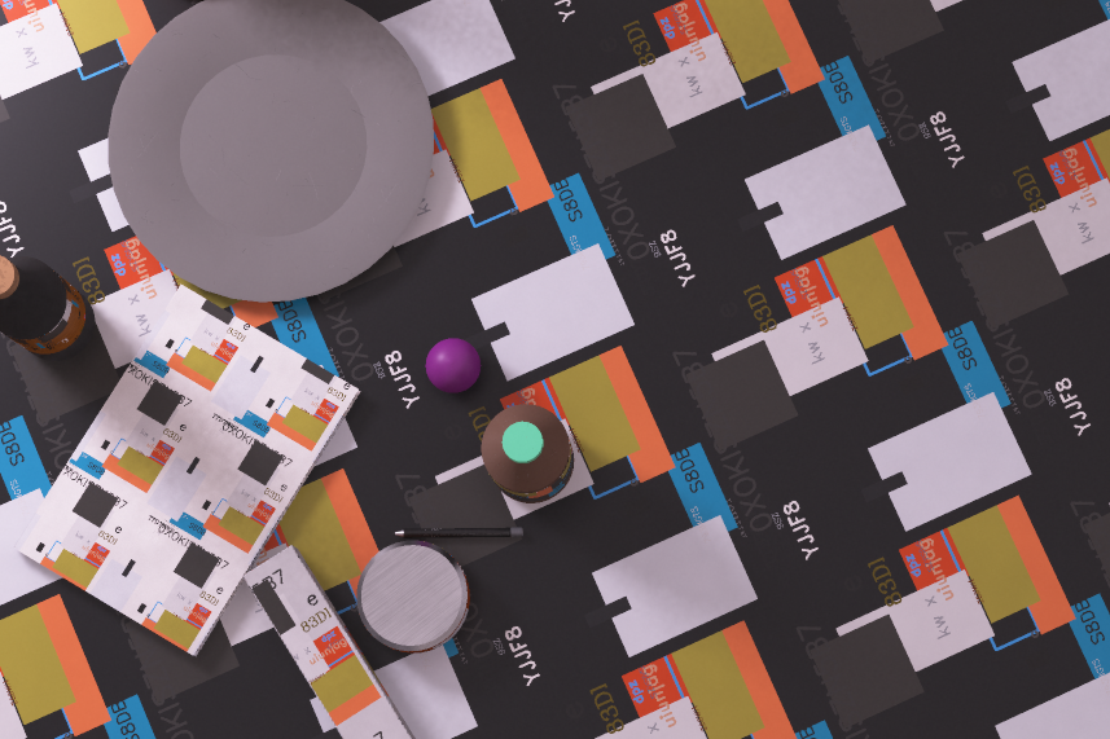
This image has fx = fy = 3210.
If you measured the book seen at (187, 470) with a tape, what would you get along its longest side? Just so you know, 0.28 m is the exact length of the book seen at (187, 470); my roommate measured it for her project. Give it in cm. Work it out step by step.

Actual size = 28.0 cm, as given
So the length is 28.0 cm.
